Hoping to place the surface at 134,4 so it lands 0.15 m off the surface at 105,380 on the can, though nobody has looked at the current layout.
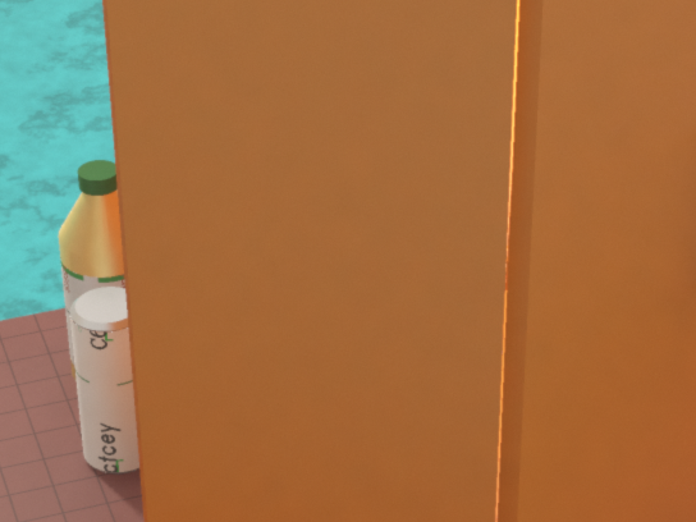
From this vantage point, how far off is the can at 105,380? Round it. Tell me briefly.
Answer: About 1.46 m.
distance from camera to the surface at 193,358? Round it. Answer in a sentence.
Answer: I'd estimate 1.17 m.
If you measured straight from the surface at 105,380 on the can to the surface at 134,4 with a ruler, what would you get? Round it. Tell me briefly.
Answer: Around 0.46 m.
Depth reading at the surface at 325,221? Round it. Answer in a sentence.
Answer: The surface at 325,221 sits about 1.11 m away.
